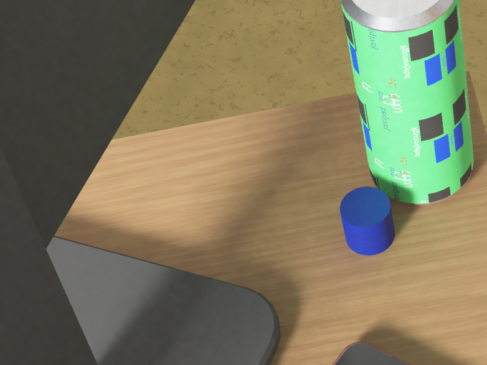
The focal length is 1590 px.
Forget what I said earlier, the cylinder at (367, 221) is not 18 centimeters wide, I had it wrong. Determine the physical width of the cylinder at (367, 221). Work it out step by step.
Distance ~ 76.8 cm
Edge pixels: (343, 224), (392, 216)
Span in pixels = sqrt((392 - 343)**2 + (224 - 216)**2) = 50 px
Physical span = distance * span in pixels / focal length = 76.8 * 50 / 1590 = 2.4 cm
